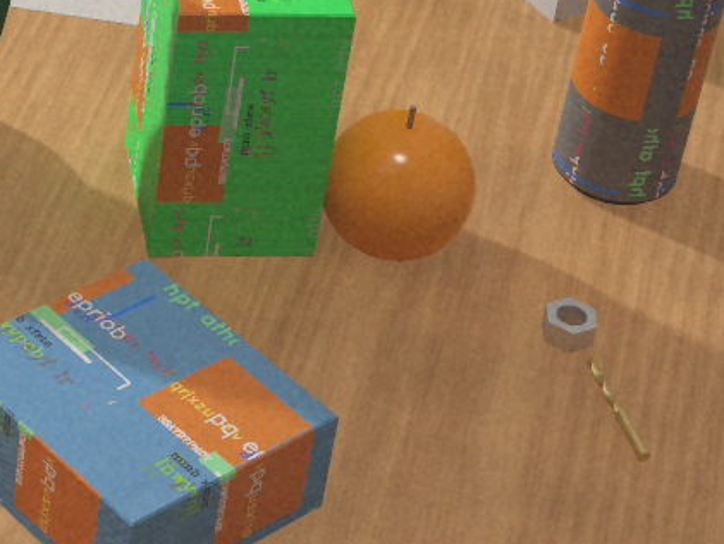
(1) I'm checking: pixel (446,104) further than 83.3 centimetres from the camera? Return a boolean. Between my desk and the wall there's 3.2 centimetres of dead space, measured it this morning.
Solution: true
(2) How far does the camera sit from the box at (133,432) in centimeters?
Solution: 91.3
